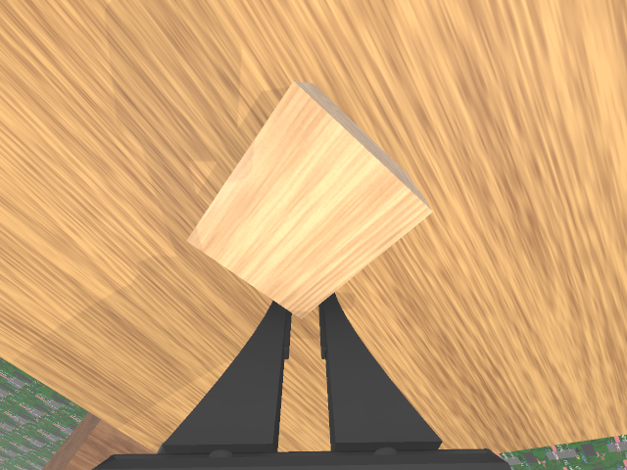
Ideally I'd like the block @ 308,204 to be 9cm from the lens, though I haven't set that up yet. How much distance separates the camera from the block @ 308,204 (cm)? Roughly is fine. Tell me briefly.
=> Around 8cm.
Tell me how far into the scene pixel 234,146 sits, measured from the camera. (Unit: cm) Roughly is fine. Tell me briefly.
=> 11cm, roughly.
